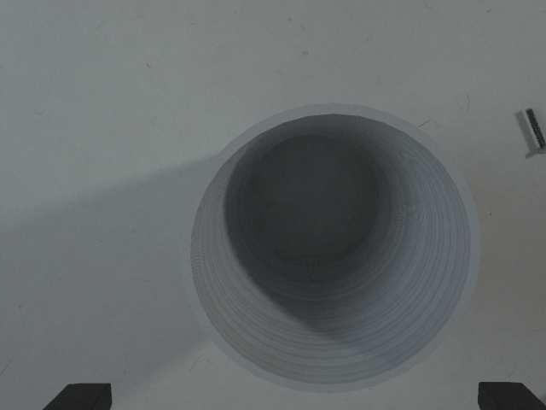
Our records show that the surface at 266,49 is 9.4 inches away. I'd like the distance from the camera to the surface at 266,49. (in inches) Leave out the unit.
9.4
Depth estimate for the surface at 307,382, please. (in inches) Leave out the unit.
6.7
